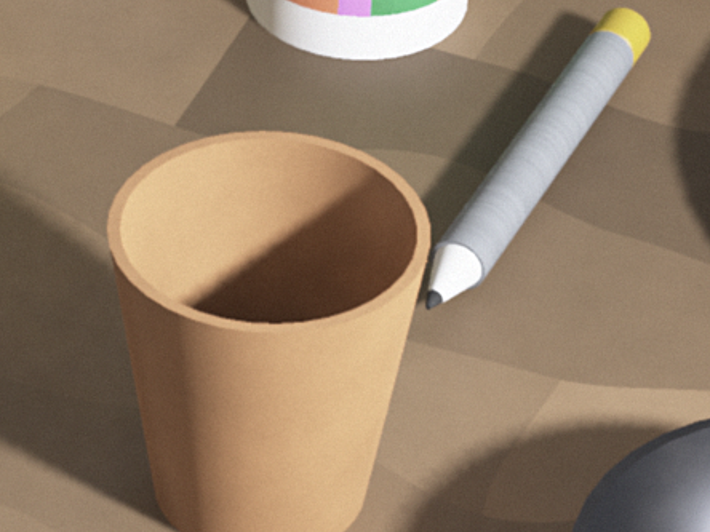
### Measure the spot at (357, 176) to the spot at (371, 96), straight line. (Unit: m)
0.159 m.

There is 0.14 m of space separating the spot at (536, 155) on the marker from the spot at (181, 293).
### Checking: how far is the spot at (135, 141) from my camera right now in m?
0.882 m.

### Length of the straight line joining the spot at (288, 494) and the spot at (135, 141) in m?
0.176 m.

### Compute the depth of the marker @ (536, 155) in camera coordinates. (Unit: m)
0.861 m.

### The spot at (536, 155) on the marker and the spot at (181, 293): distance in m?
0.14 m.

